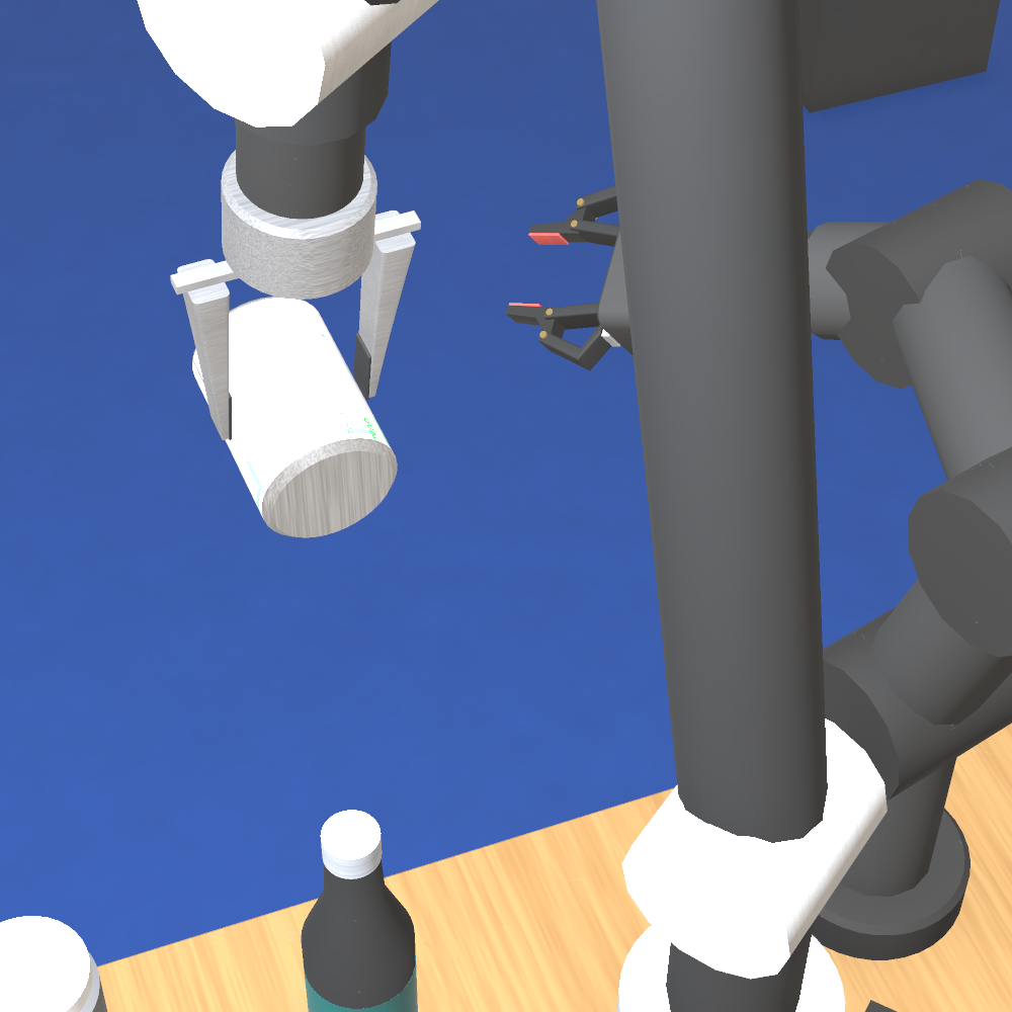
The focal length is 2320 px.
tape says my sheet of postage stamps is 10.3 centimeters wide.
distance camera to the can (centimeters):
115.9
